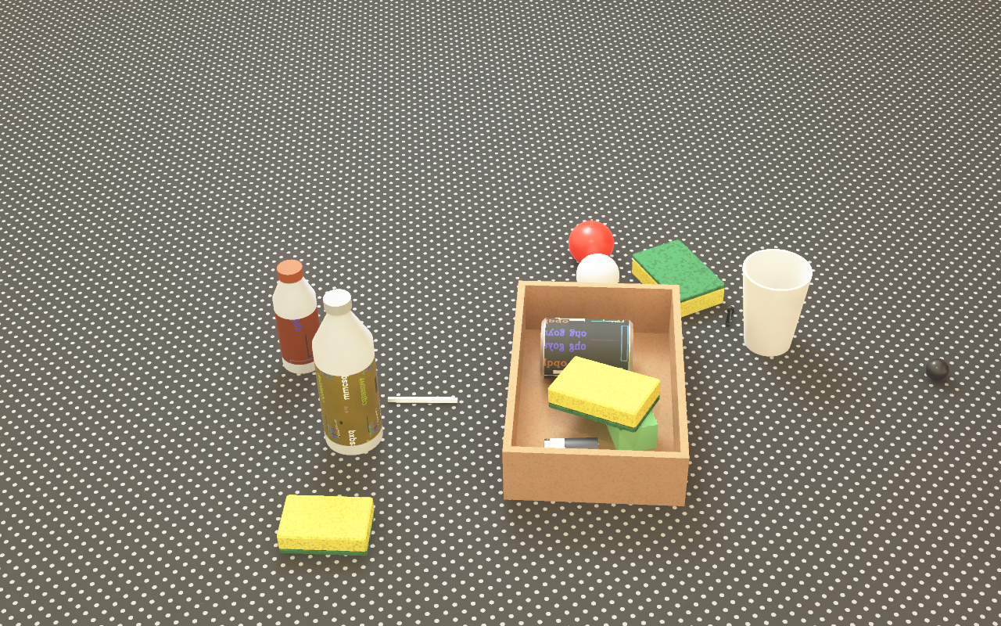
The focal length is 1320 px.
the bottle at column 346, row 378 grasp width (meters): 0.07
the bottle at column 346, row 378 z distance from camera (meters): 1.45
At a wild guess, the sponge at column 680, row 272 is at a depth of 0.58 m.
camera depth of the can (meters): 1.56
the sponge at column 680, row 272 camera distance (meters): 1.72
